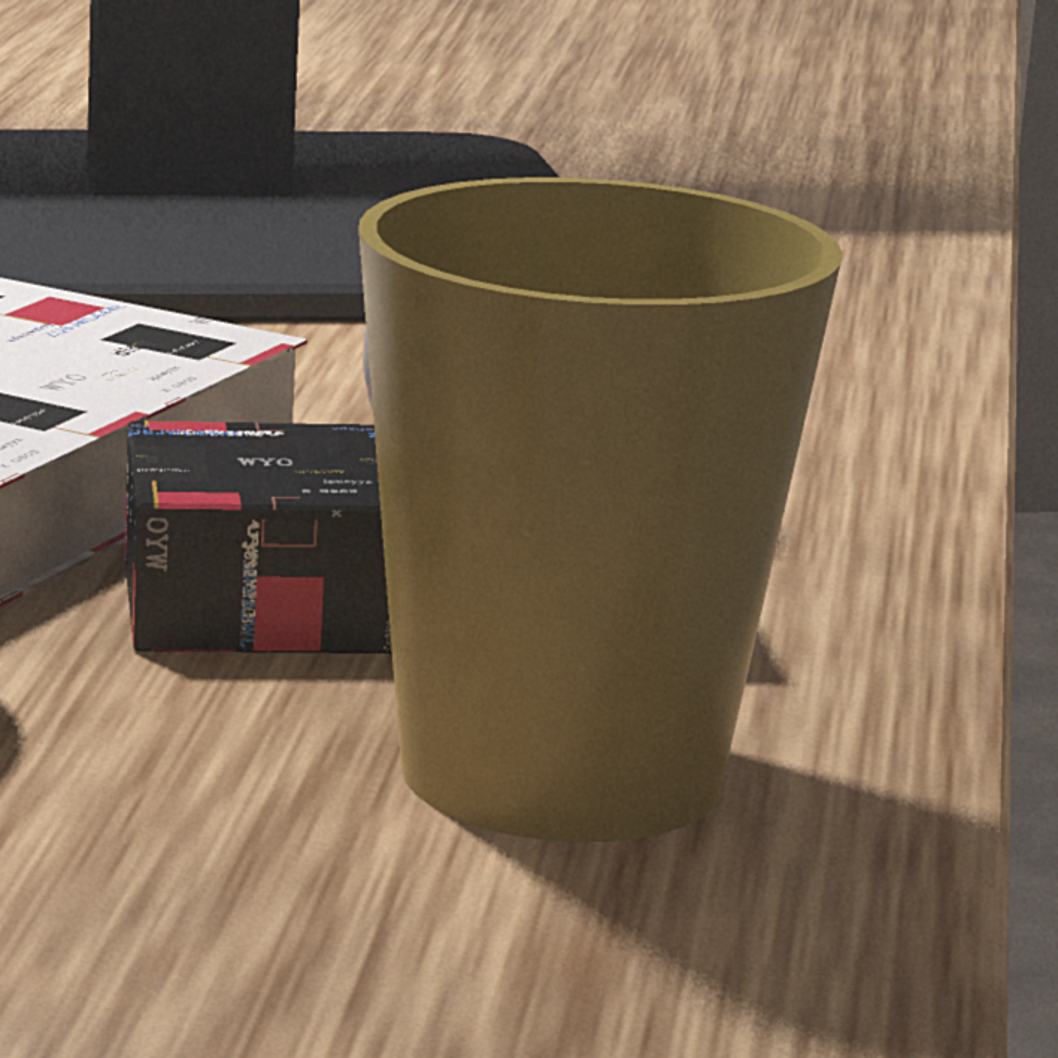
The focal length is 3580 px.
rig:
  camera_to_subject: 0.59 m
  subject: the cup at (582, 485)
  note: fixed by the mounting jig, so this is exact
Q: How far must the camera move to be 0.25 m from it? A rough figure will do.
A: That comes to 0.34 m.
